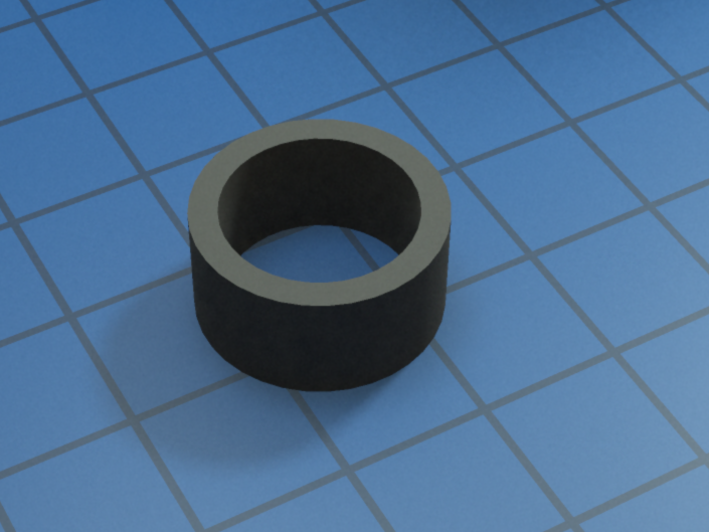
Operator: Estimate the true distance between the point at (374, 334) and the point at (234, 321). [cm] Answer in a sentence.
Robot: My estimate is 5.2 cm.
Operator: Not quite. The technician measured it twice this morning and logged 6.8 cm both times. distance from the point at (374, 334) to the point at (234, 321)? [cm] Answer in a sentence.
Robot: I get 6.8 cm.
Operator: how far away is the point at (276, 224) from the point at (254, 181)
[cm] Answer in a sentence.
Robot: It comes to 4 cm.
